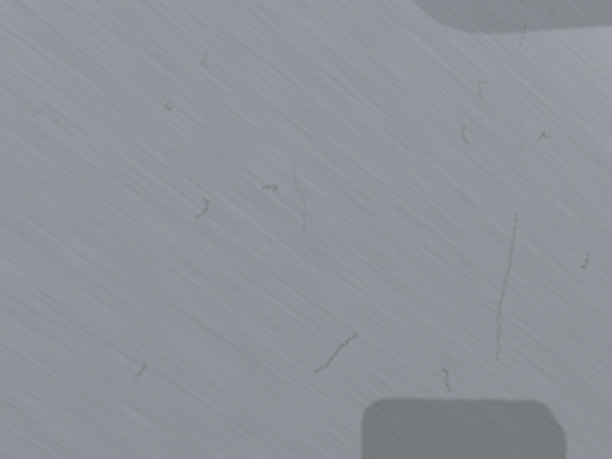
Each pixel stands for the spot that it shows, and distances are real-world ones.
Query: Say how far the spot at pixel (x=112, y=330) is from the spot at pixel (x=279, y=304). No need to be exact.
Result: 0.05 metres.
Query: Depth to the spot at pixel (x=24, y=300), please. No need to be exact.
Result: 0.39 metres.
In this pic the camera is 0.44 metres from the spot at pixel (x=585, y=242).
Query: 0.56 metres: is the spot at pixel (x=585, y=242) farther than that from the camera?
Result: Nope.
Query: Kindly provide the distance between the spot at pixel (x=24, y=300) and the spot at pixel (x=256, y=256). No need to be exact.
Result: 0.07 metres.
